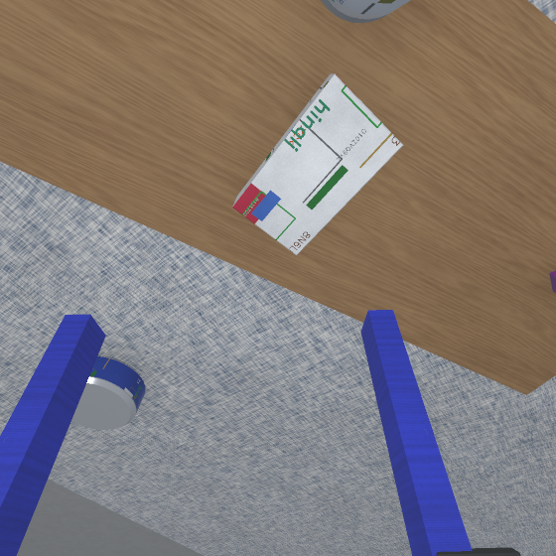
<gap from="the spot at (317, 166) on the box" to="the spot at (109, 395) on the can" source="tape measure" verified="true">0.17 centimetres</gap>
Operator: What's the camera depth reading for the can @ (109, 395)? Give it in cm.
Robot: 31.4 centimetres
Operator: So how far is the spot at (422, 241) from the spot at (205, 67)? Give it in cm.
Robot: 19.9 centimetres
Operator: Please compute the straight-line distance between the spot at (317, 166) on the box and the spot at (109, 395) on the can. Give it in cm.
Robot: About 29.1 centimetres, going by the photo. Is 0.17 centimetres a typo?
